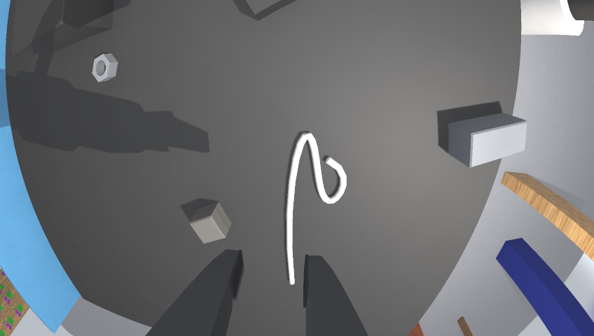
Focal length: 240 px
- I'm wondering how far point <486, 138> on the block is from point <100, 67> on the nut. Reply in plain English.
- It comes to 15 inches.
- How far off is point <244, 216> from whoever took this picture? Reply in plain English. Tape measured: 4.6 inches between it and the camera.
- That's given as 4.6 inches.
